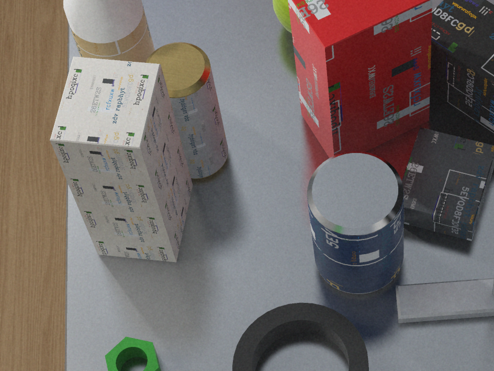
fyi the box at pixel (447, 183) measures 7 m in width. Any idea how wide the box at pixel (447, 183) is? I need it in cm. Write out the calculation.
7 m can't be right, so I'll go by the picture.
Distance ~ 114.6 cm
Endpoints: (404, 172), (486, 193)
Apparent span = sqrt((486 - 404)**2 + (193 - 172)**2) = 85 px
Focal length ~ 1380 px
Physical span = distance * apparent span / focal length = 114.6 * 85 / 1380 = 7.1 cm
